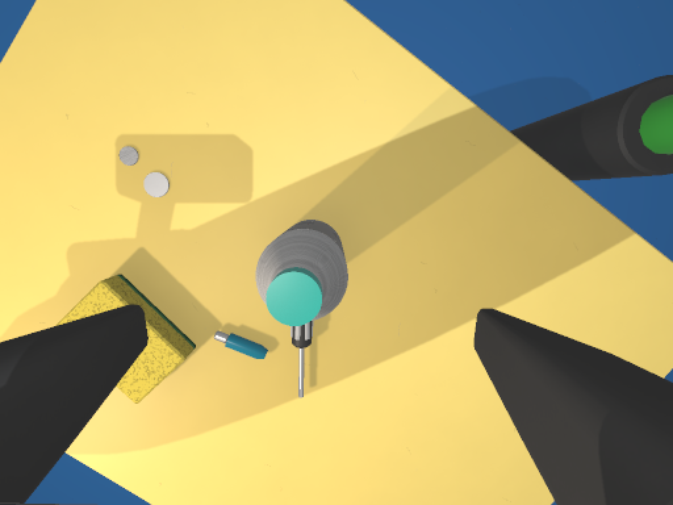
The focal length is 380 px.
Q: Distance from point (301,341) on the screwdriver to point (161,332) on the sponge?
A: Measured point to point, point (161,332) on the sponge and point (301,341) on the screwdriver are 13.5 cm apart.
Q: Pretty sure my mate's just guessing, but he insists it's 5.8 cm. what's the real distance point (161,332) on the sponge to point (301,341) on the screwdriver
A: Going straight from point (161,332) on the sponge to point (301,341) on the screwdriver covers 13.5 cm.
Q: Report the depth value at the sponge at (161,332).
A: Measured from the camera, the sponge at (161,332) is 36.3 cm away.
